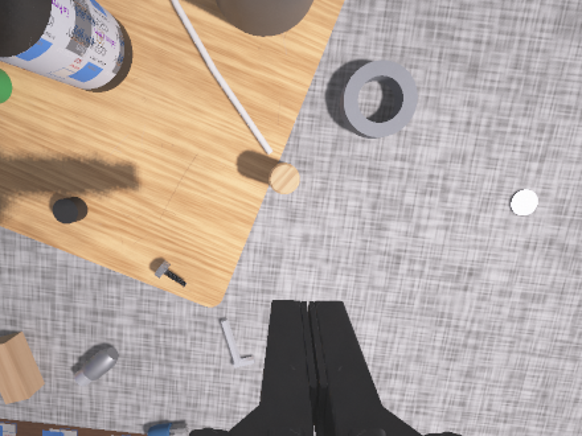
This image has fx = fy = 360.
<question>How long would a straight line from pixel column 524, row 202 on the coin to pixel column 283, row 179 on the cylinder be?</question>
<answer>approximately 7.7 inches</answer>
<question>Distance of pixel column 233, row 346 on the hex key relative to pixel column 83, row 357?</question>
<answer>approximately 5.3 inches</answer>
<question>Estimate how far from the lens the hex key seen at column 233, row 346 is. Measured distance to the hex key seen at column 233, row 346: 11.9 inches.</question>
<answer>11.9 inches</answer>
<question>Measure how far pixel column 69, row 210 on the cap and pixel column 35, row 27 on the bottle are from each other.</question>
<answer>approximately 5.6 inches</answer>
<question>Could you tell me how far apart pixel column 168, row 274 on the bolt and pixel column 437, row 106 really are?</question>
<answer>approximately 9.7 inches</answer>
